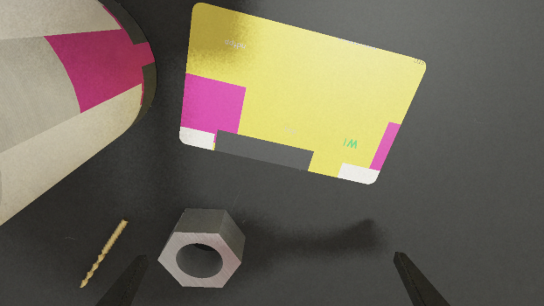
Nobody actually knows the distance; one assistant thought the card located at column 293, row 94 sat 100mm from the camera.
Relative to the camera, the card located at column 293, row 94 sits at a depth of 112mm.
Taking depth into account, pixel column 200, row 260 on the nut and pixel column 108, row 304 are 49mm apart.
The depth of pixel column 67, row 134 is 63mm.
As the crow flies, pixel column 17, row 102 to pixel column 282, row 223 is 111mm.
